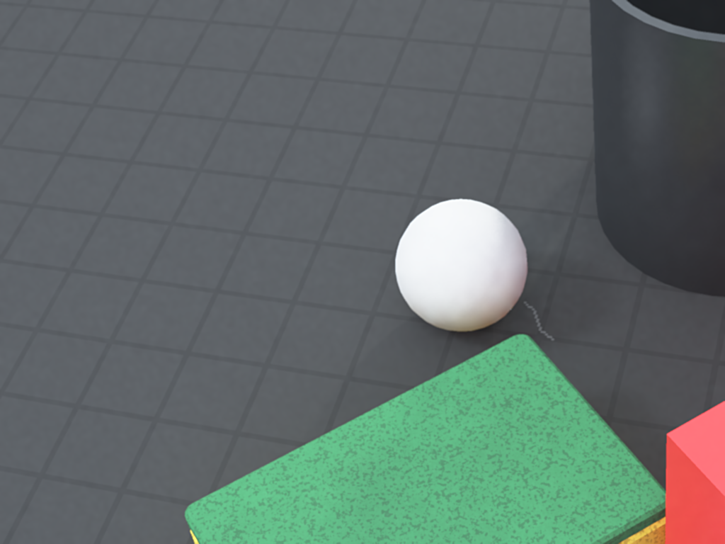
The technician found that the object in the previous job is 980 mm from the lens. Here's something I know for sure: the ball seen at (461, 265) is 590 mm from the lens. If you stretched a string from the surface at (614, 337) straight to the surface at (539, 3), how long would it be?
214 mm
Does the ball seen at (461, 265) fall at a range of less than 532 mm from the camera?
No
